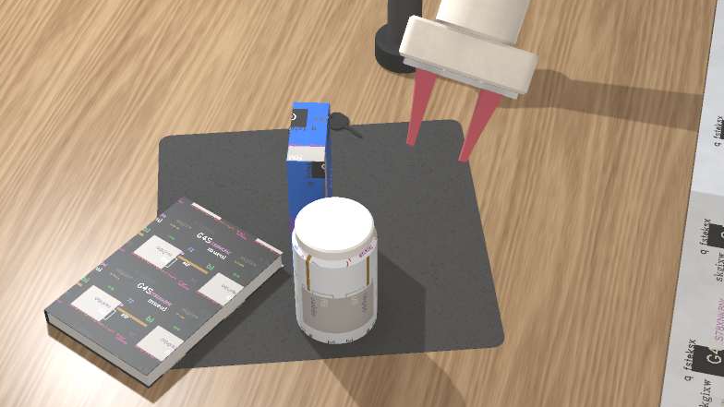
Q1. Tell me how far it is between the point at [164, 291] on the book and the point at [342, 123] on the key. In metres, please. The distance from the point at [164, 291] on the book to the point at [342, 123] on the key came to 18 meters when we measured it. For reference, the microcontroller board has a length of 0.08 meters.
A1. Roughly 0.35 meters. The 18 meters figure must have the wrong number or unit.

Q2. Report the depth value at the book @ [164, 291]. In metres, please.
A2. 1.52 meters

